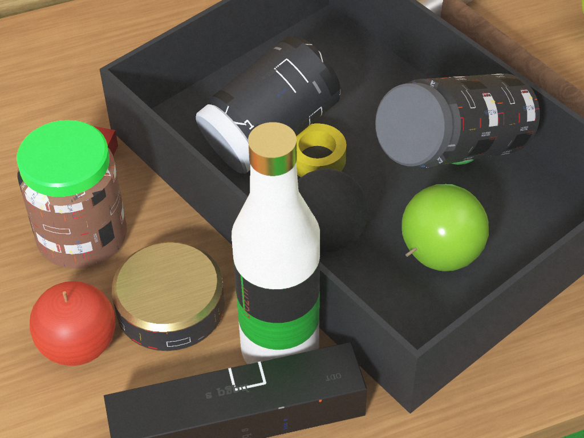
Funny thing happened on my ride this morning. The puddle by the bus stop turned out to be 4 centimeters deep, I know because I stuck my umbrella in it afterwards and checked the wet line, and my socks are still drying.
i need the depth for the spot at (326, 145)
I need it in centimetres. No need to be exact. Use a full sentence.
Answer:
The z-distance from the camera to the spot at (326, 145) is 104 centimeters.
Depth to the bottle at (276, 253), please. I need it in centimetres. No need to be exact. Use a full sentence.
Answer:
The bottle at (276, 253) has a depth from the camera of 79 centimeters.
